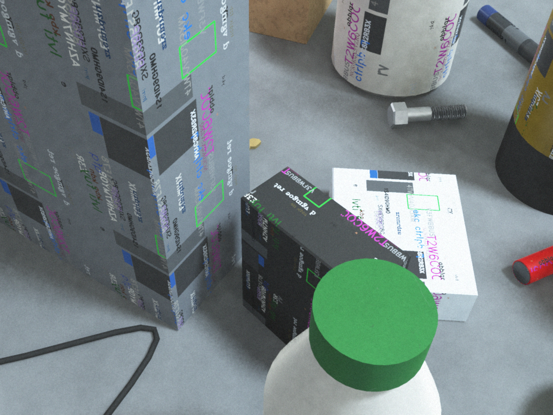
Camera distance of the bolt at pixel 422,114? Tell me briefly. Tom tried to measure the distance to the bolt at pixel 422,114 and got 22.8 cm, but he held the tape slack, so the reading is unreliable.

The bolt at pixel 422,114 has a depth from the camera of 43.3 cm.

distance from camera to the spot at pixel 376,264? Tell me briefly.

Relative to the camera, the spot at pixel 376,264 sits at a depth of 16.3 cm.

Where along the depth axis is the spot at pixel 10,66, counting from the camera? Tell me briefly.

The distance between the lens and the spot at pixel 10,66 is 25.2 cm.

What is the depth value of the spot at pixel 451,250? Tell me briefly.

Along the camera's viewing axis, the spot at pixel 451,250 is 33.6 cm out.

